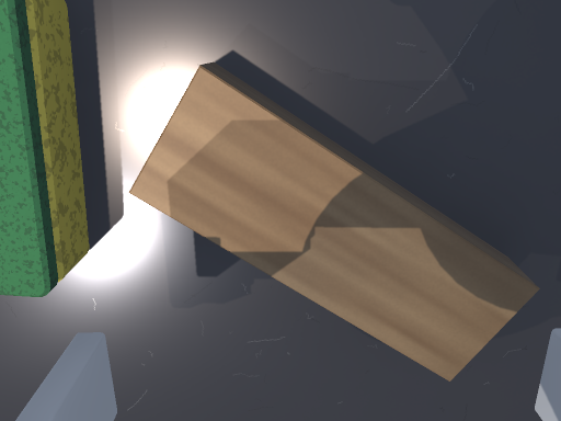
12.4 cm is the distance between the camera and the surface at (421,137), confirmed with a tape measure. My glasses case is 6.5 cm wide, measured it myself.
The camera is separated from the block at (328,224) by 11.2 cm.
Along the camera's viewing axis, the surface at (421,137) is 12.4 cm out.
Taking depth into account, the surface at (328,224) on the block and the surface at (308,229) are 0.5 cm apart.
